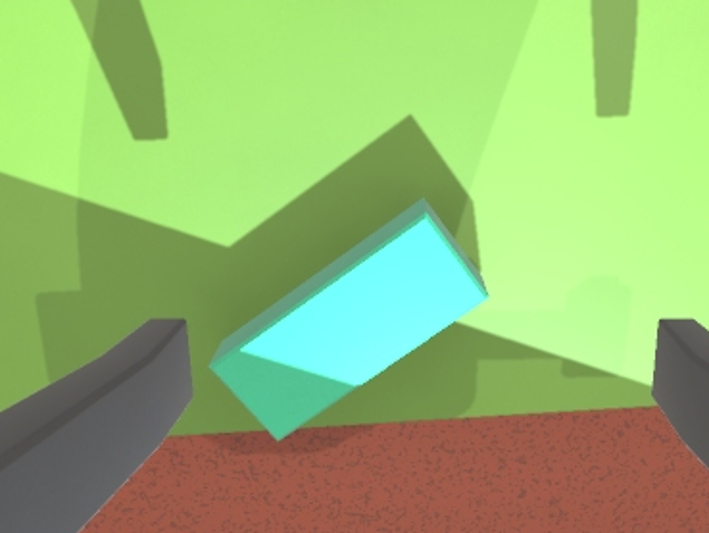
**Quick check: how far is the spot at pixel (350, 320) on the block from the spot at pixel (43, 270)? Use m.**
0.078

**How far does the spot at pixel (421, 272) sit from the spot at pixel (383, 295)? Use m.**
0.011

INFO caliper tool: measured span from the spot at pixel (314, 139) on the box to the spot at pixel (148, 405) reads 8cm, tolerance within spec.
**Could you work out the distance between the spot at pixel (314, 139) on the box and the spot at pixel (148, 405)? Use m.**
0.08

